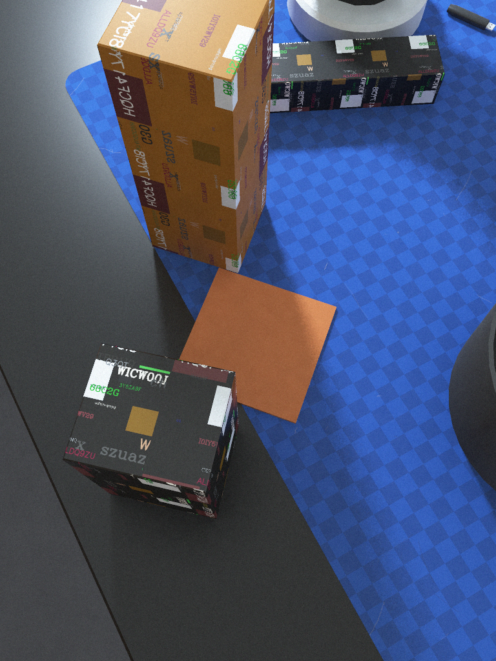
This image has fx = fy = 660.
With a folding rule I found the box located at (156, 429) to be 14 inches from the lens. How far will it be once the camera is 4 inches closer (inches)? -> 10 inches
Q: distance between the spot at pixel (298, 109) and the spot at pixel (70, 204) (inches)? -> 9 inches
